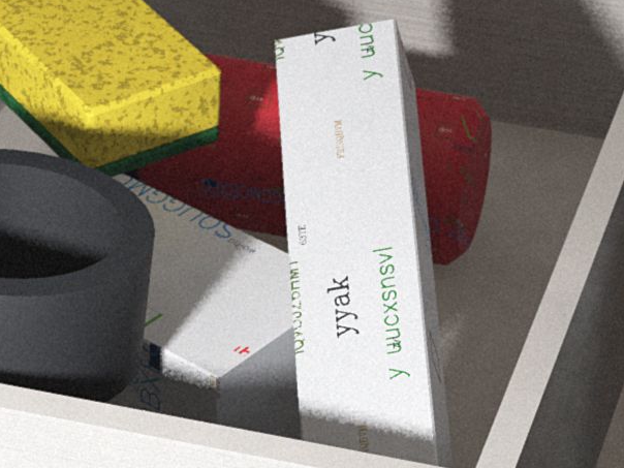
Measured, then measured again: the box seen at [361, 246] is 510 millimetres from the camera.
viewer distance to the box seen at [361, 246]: 510 millimetres
